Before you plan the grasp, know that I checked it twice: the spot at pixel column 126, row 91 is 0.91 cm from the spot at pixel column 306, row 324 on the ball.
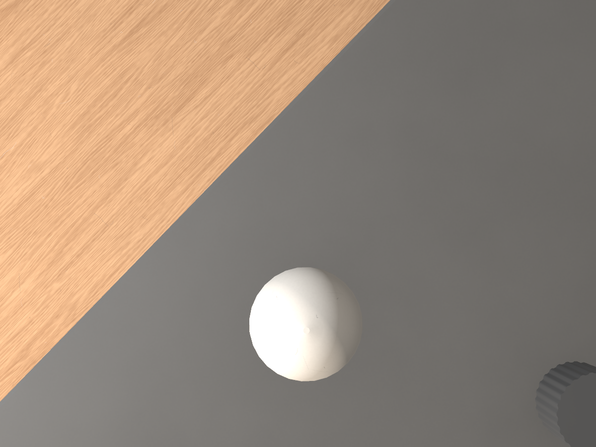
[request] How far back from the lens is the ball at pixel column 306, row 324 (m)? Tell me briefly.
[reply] Approximately 0.241 m.
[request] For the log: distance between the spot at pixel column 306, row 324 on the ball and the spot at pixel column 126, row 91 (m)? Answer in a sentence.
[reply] Roughly 0.911 m. The 0.91 cm figure must have the wrong number or unit.
